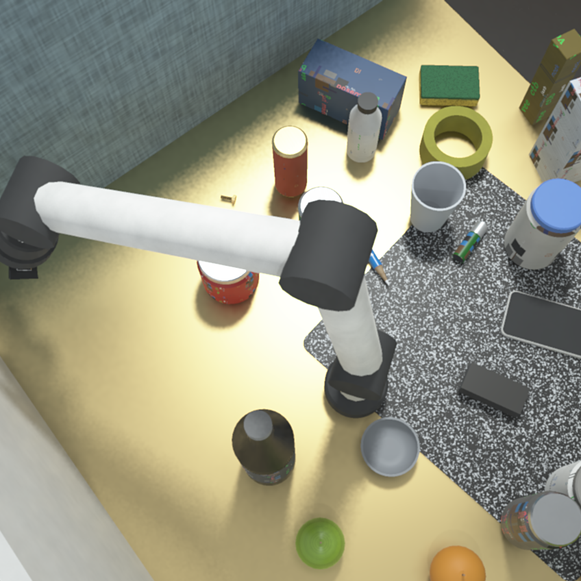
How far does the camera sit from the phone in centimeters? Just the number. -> 114.9
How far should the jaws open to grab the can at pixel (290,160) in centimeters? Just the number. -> 5
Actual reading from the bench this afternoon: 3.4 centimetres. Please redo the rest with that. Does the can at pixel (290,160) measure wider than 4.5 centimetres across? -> Nope.
